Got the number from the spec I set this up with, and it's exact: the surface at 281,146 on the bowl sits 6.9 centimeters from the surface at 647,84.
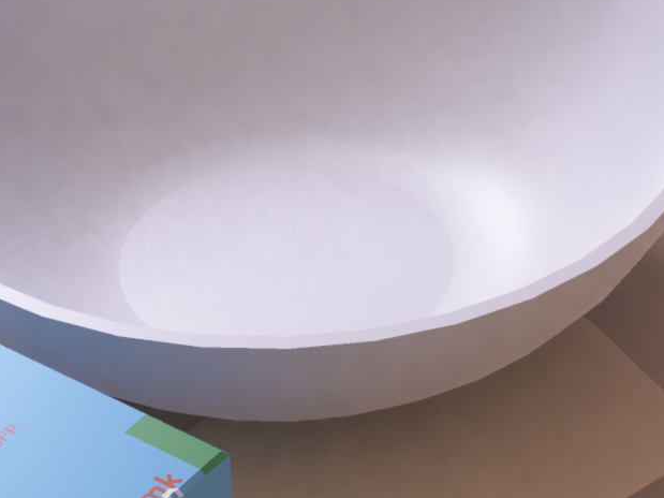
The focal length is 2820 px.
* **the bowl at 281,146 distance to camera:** 49.8 centimeters
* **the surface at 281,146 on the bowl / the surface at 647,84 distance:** 6.9 centimeters
